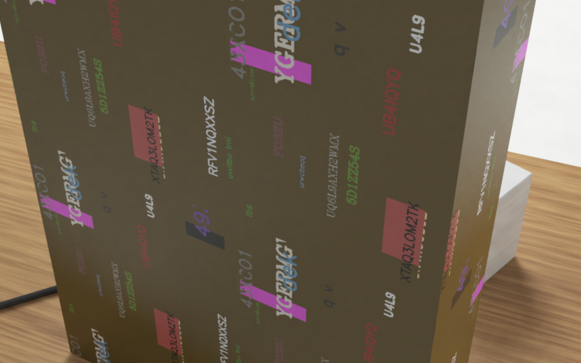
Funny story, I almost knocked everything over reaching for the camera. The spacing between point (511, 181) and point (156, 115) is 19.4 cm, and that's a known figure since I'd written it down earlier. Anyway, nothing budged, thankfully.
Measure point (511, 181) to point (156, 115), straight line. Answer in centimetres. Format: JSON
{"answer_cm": 19.4}

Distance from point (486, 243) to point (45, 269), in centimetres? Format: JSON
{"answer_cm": 23.6}

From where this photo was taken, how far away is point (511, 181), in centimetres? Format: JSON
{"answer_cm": 40.8}

